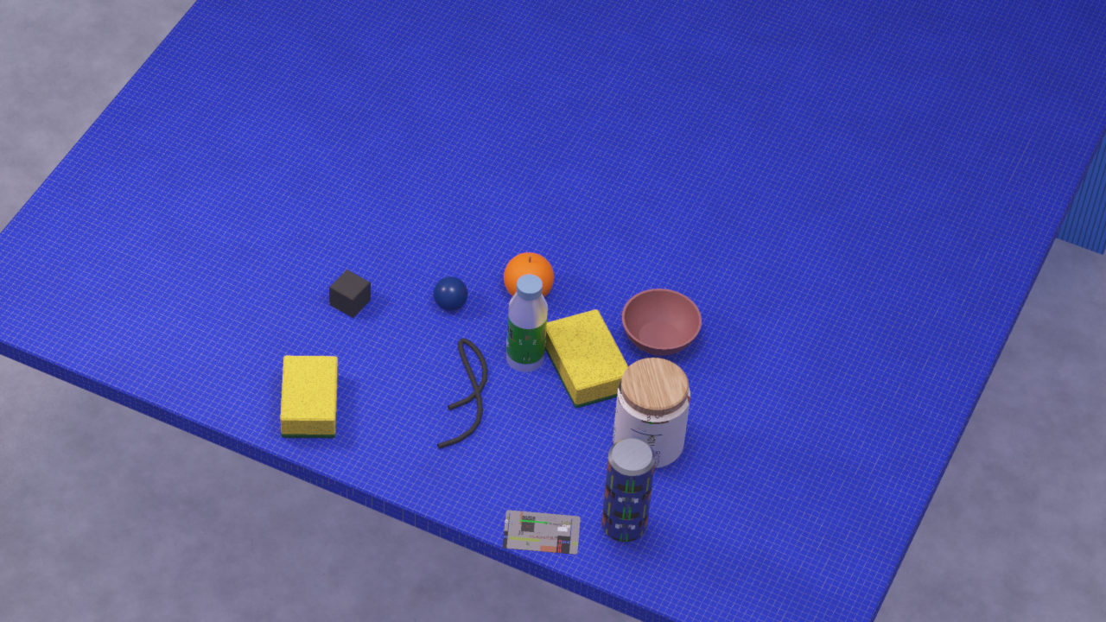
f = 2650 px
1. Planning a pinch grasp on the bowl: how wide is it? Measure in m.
about 0.1 m
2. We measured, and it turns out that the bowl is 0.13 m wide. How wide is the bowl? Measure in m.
0.13 m
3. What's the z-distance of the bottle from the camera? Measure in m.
about 4.26 m
